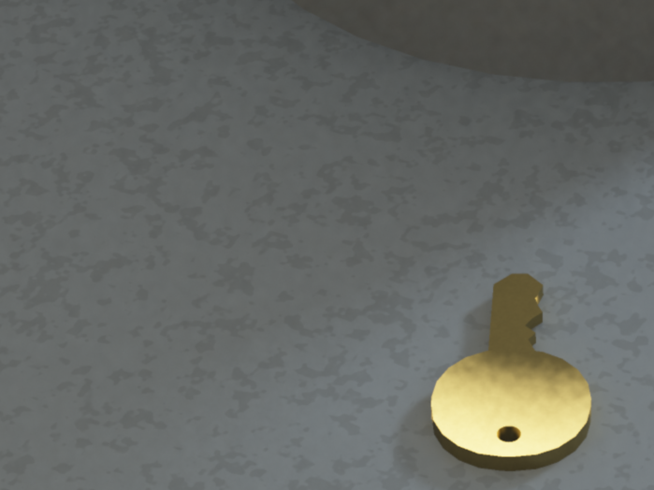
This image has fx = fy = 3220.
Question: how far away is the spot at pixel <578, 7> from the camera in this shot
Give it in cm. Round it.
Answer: It's 59 cm away.

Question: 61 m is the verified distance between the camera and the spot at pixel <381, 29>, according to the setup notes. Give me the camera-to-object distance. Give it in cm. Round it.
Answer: That 61 m doesn't fit this picture. I'd estimate 61 cm.

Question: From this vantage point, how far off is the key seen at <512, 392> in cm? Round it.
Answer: Its depth is about 53 cm.

